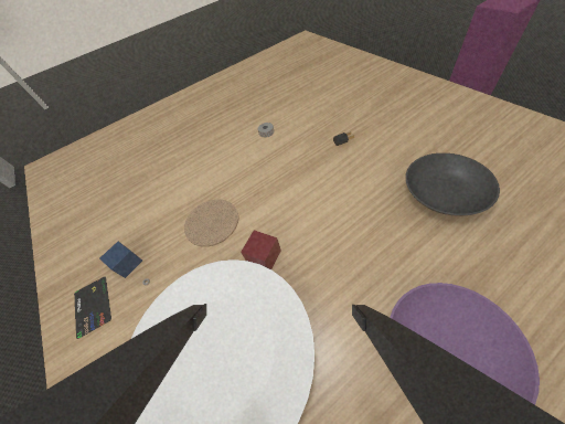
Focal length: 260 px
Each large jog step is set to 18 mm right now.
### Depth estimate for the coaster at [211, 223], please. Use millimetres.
482

